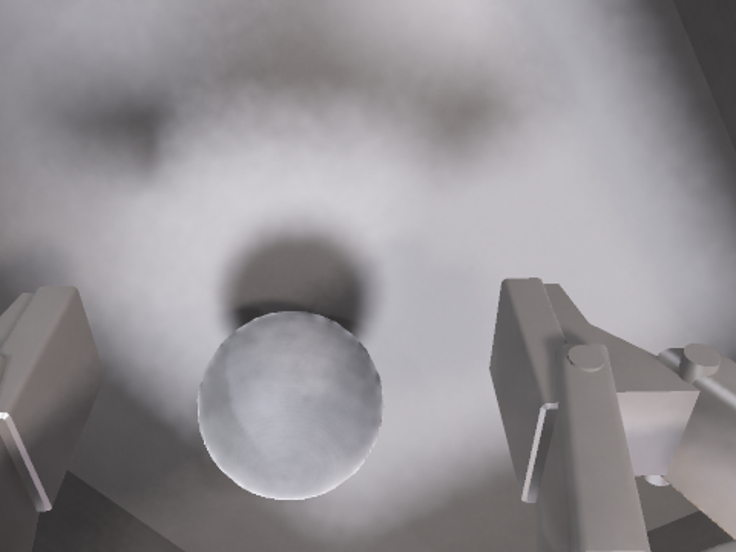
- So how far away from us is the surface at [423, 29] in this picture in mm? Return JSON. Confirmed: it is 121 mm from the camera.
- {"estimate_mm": 121}
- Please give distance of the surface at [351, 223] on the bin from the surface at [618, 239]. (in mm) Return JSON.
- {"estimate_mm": 58}
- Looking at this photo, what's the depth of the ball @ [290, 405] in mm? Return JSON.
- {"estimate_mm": 124}
